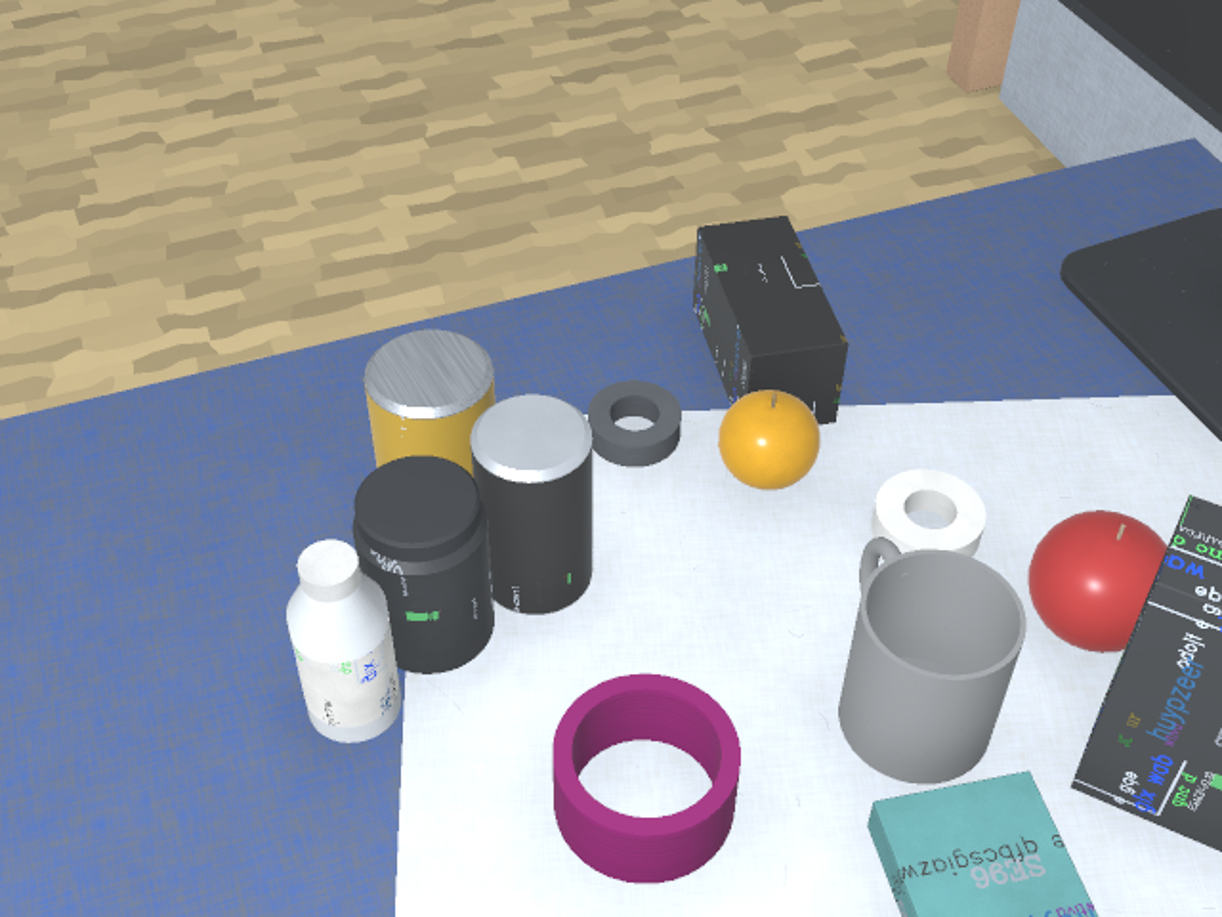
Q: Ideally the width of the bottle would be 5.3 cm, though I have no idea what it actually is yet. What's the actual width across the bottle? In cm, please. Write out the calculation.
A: Depth ≈ 78.9 cm
Edge pixels: (295, 650), (390, 631)
Span in the image = √((390 - 295)² + (650 - 631)²) = 97 px
Focal length ≈ 1540 px
True span = depth × span in the image / focal length = 78.9 × 97 / 1540 = 5.0 cm
